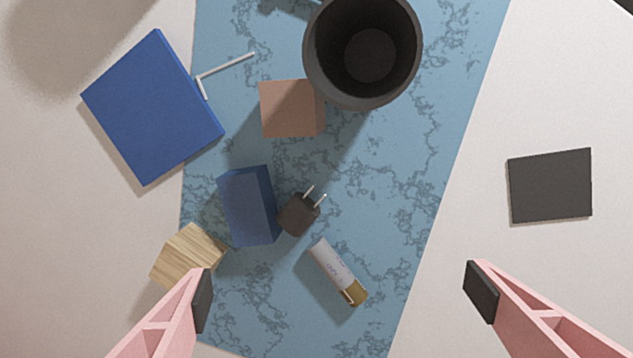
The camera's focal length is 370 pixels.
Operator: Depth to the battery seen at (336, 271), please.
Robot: roughly 0.333 m
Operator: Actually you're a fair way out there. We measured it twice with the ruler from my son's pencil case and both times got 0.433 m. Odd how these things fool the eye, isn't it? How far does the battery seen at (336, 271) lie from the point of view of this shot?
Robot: 0.433 m
